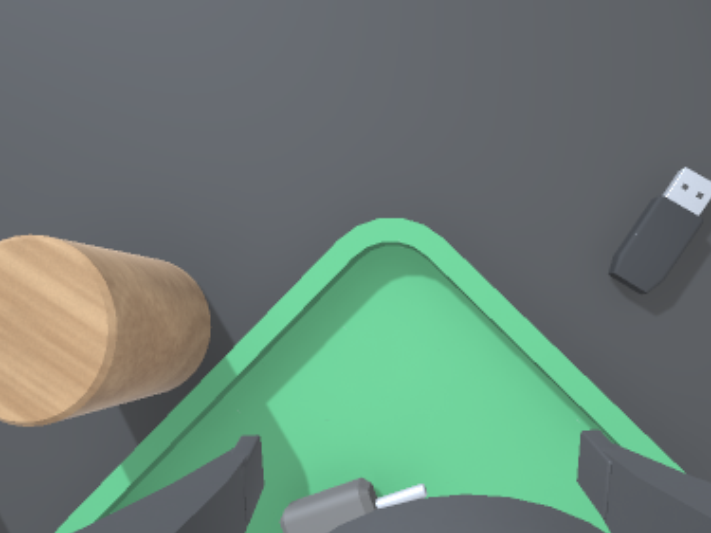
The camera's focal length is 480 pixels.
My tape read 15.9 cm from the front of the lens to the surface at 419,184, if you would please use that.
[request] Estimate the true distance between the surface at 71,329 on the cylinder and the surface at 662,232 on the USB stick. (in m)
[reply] 0.161 metres
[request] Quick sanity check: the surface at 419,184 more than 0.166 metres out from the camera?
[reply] No
